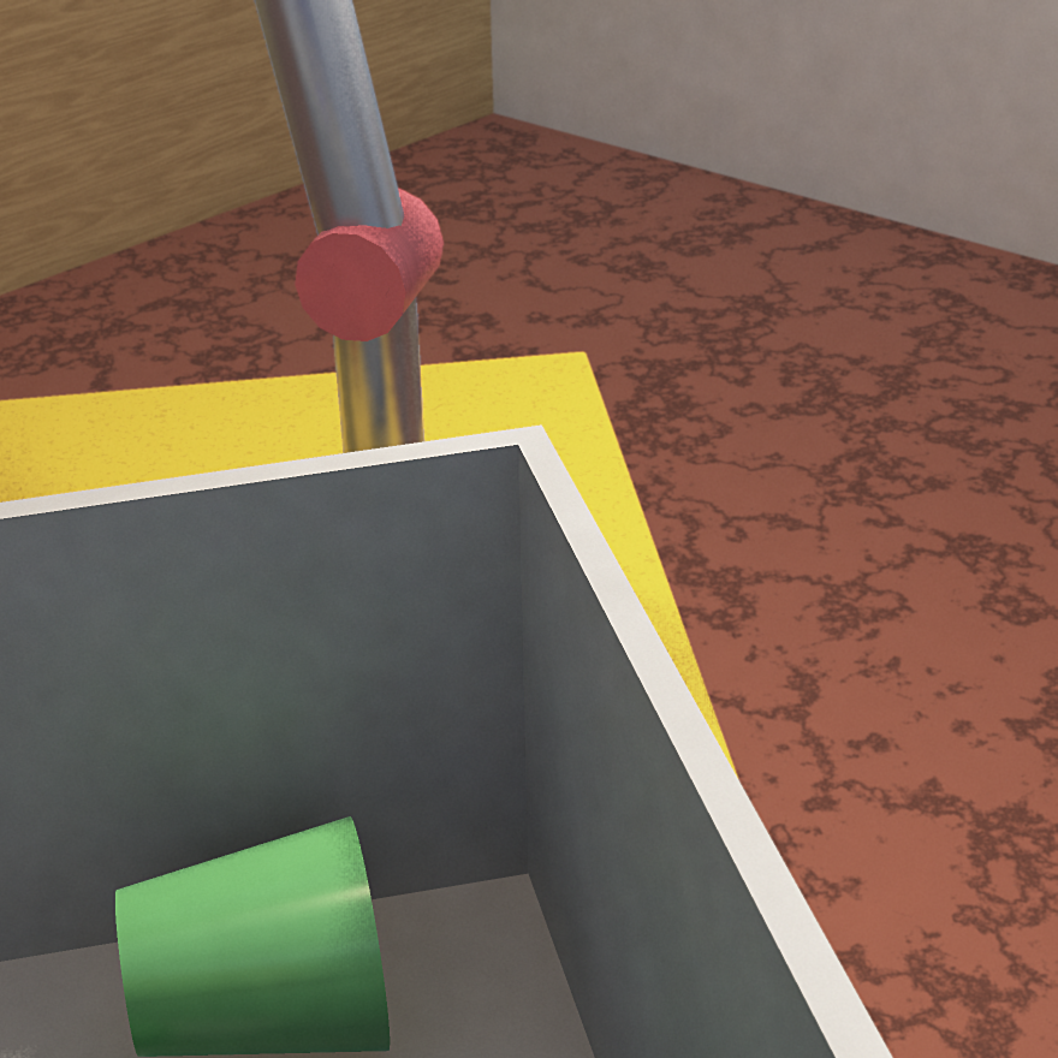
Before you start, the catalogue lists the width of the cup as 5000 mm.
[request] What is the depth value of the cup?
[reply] Approximately 613 mm
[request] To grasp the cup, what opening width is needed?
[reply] It looks closer to 95 mm, so I'd double-check that 5000 mm.
